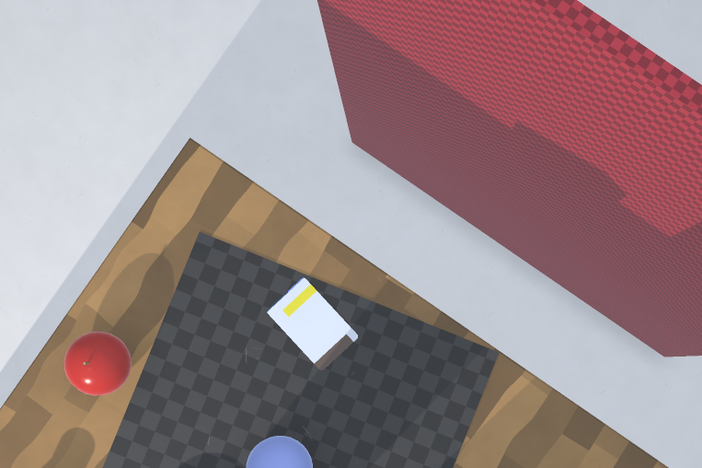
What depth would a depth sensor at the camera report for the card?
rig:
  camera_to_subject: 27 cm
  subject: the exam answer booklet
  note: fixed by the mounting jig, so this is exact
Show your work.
True size ~ 5.3 cm
Edge pixels: (293, 341), (330, 307)
Size in the image = sqrt((330 - 293)**2 + (341 - 307)**2) = 50 px
Focal length ~ 920 px
Distance from the camera = focal length * true size / size in the image = 920 * 5.3 / 50 = 97.5 cm
